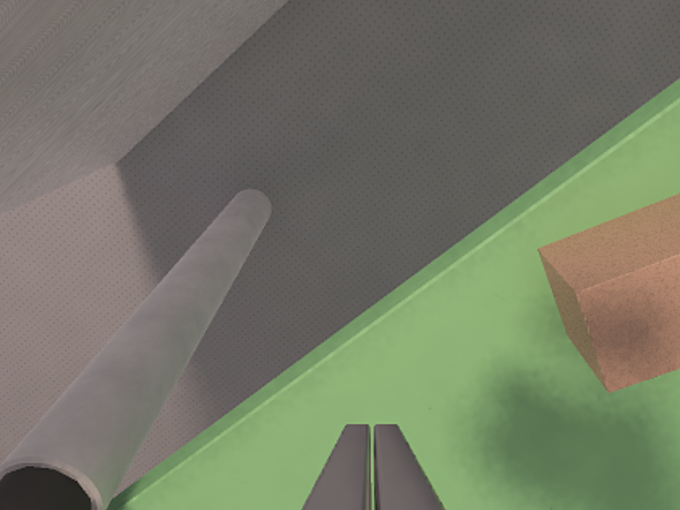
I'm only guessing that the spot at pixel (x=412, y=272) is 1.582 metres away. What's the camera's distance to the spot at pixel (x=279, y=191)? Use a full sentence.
Seen from the camera, the spot at pixel (x=279, y=191) lies at a depth of 1.167 metres.
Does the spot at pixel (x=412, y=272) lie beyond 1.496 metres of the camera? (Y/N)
N
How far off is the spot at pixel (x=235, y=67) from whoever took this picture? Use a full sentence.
The distance from the camera to the spot at pixel (x=235, y=67) is 1.07 metres.
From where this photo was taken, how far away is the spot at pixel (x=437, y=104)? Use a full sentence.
Along the camera's viewing axis, the spot at pixel (x=437, y=104) is 1.078 metres out.
